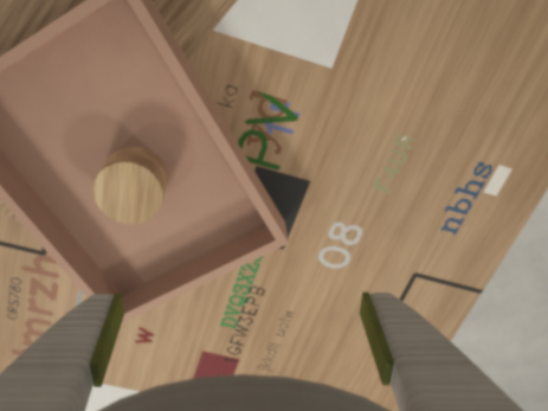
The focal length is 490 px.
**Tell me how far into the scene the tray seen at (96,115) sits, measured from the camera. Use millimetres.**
254 mm

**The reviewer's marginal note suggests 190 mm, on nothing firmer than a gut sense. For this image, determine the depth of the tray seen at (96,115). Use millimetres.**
254 mm

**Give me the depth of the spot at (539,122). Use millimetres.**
278 mm

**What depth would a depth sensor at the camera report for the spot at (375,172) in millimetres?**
284 mm

